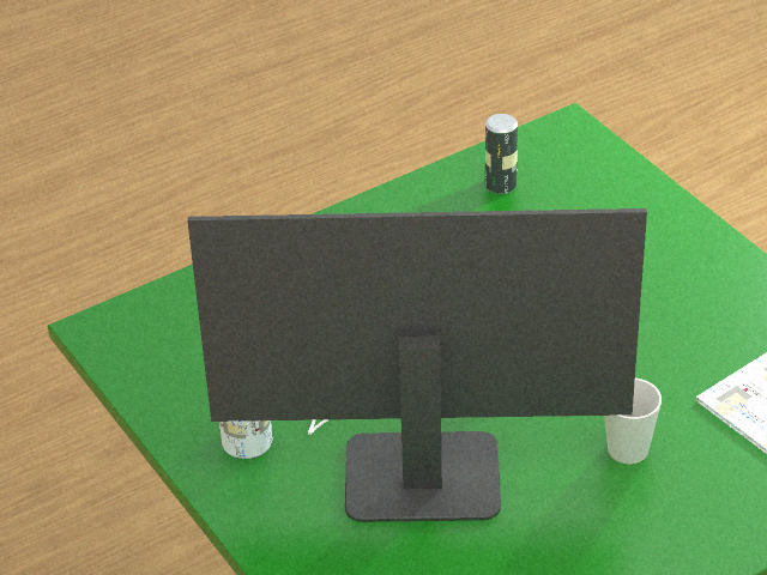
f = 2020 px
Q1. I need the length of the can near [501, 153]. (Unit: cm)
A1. That's around 14 centimeters.

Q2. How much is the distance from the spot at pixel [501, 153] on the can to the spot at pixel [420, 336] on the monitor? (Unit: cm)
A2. It comes to 69 centimeters.

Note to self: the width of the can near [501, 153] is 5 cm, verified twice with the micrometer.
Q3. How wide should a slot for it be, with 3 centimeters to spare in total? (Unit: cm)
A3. It works out to 8 centimeters.

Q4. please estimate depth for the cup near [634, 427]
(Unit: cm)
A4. Depth: 277 centimeters.

